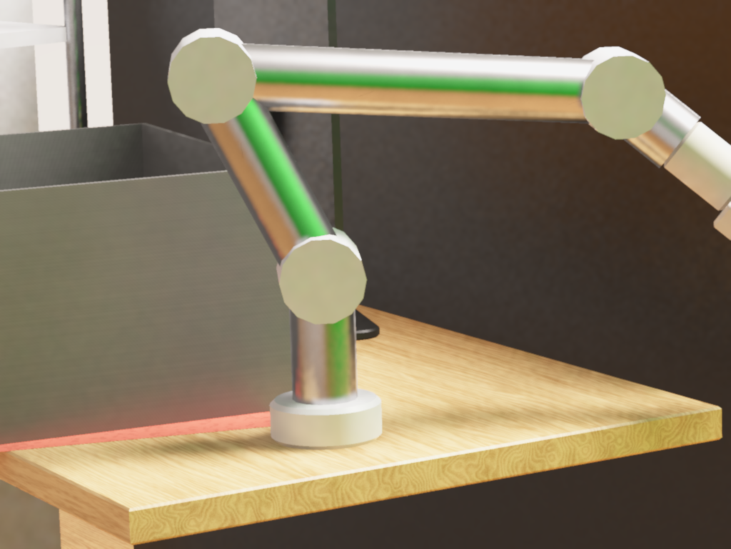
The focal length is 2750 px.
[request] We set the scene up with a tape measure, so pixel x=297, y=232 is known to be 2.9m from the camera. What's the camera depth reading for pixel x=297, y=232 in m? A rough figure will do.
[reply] 2.9m
